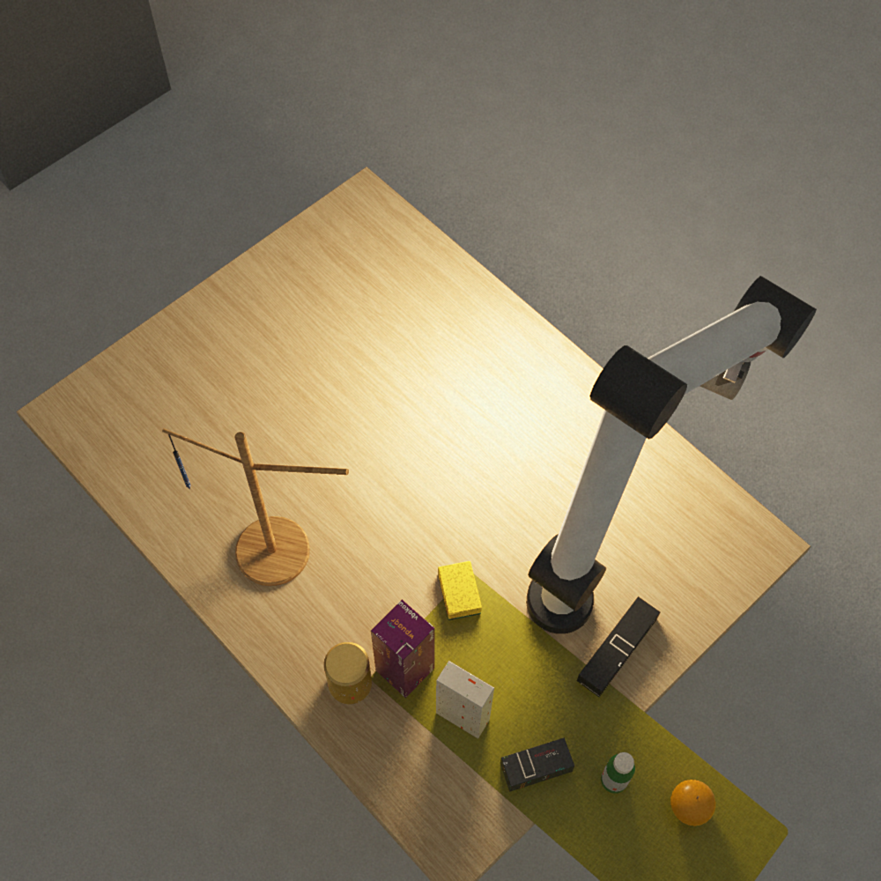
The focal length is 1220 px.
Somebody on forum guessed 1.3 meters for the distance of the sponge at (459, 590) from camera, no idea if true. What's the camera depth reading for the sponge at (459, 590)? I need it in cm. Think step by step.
Actual size ≈ 9.5 cm
Endpoints: (453, 564), (465, 616)
Apparent size = √((465 - 453)² + (616 - 564)²) = 53 px
Distance from the camera = focal length × actual size / apparent size = 1220 × 9.5 / 53 = 218.7 cm
